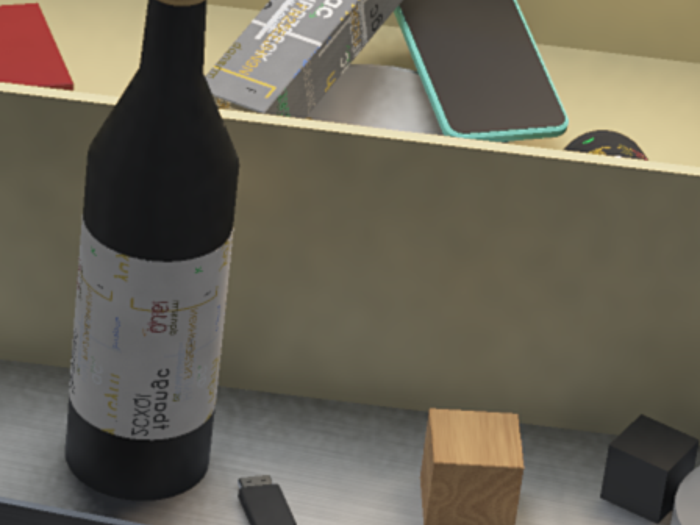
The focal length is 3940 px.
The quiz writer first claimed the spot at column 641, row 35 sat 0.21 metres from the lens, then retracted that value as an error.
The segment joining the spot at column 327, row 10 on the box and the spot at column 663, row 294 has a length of 0.3 metres.
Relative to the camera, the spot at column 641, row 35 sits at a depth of 2.43 metres.
